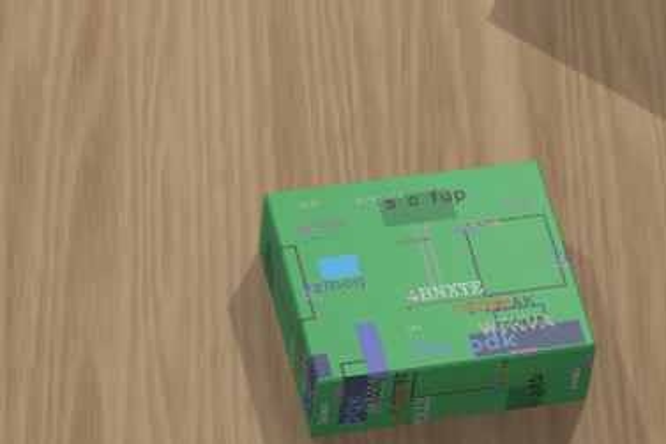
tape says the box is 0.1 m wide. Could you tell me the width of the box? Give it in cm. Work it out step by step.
Actual span = 10.0 cm (given)
There's nothing to calculate: the width is 10.0 cm.
